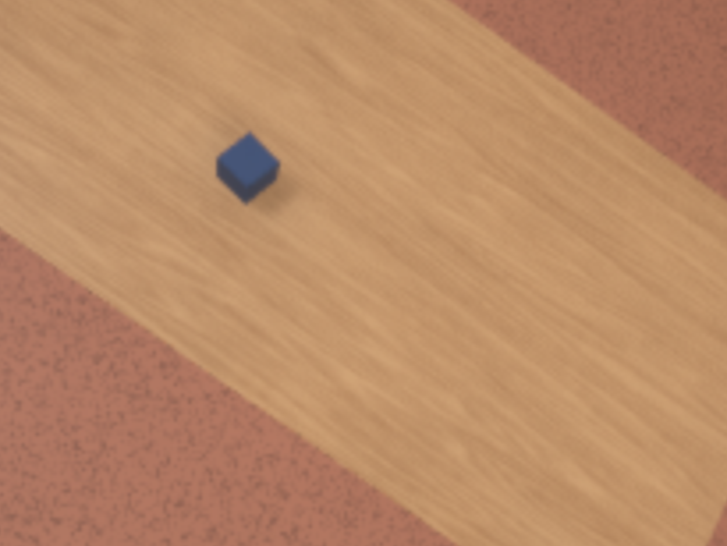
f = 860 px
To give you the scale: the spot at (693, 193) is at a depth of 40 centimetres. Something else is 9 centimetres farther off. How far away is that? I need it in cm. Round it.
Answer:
49 centimetres
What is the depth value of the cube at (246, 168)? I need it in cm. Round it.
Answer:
34 centimetres
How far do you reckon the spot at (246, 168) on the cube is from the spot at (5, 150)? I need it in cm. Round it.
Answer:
9 centimetres
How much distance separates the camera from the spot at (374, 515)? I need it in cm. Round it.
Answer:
32 centimetres
